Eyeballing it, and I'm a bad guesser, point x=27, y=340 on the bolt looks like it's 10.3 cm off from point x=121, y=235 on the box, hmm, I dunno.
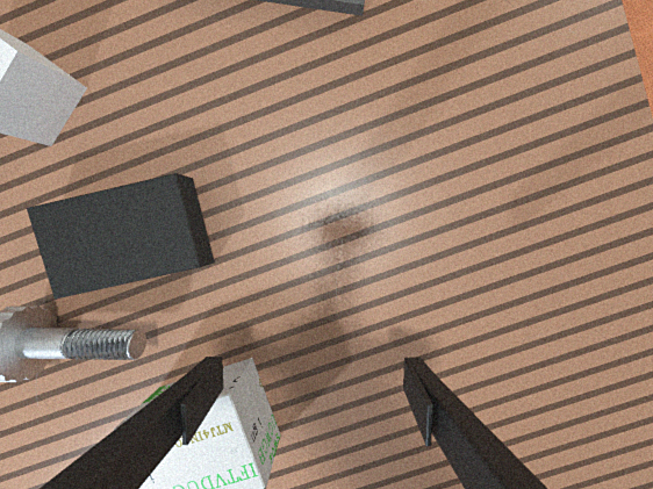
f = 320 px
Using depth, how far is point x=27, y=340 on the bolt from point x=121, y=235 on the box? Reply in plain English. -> The Euclidean distance from point x=27, y=340 on the bolt to point x=121, y=235 on the box measures 8.9 cm.
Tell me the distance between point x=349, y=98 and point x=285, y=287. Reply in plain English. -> The vector from point x=349, y=98 to point x=285, y=287 has a length of 13.6 cm.
